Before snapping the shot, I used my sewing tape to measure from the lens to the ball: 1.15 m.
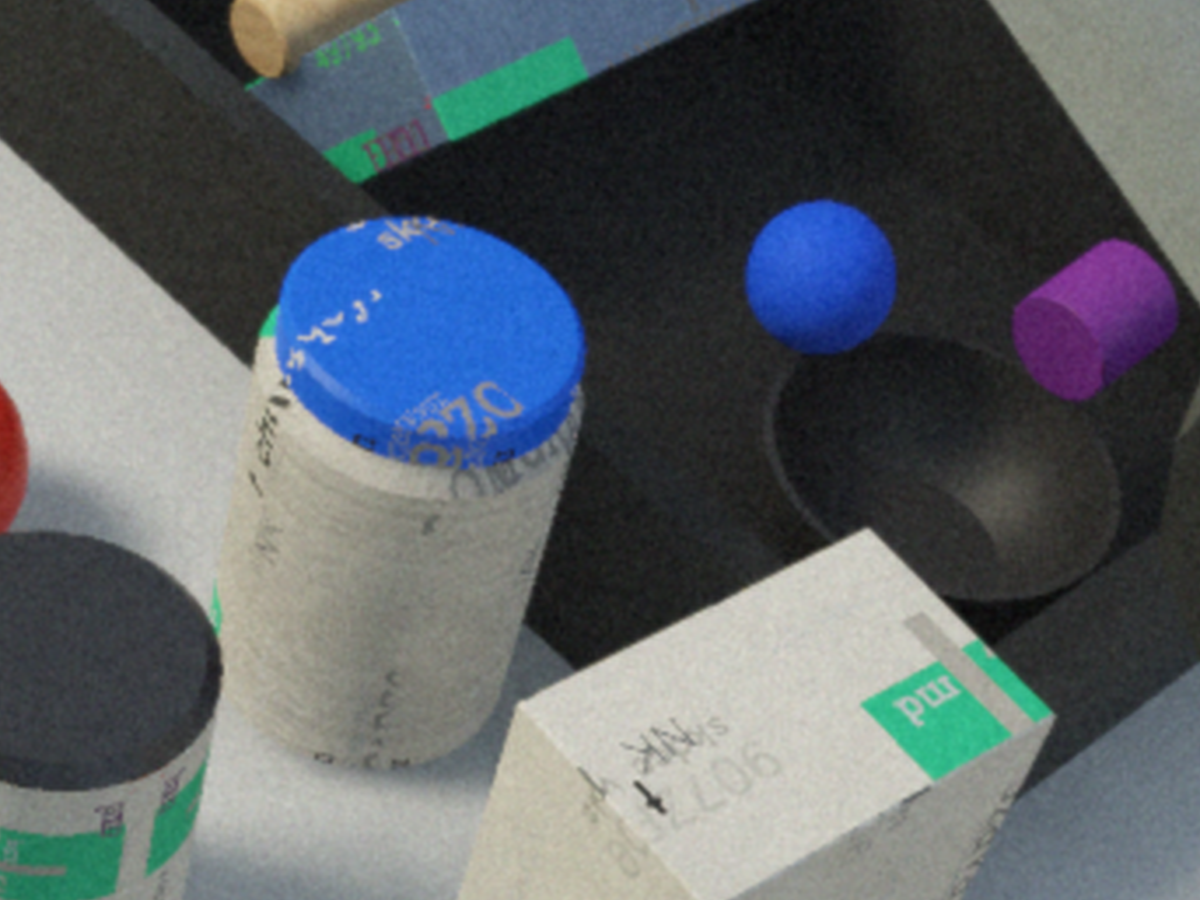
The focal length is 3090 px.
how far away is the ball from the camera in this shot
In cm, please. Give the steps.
Depth ≈ 115.0 cm, as given
Answer: 115.0 cm
